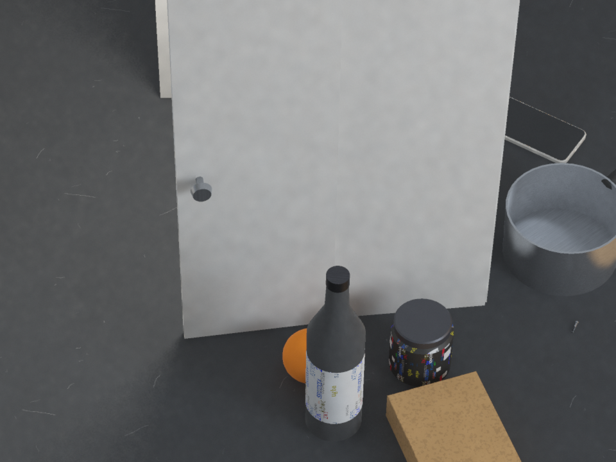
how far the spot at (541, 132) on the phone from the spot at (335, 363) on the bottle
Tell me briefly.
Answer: 2.2 feet or so.
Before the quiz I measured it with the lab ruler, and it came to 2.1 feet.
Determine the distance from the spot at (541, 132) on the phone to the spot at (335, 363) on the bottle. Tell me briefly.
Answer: It's 2.1 feet.
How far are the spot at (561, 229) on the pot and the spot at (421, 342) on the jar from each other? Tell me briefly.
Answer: I get 1.2 feet.
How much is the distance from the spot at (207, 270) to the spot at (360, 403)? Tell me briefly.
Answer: Straight line: 0.9 feet.
